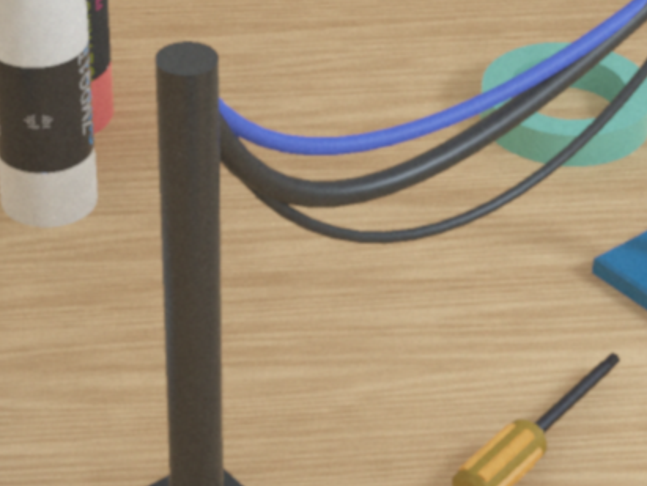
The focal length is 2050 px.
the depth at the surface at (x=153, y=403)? 113 cm
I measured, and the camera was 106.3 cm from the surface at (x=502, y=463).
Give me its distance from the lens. 106.3 cm
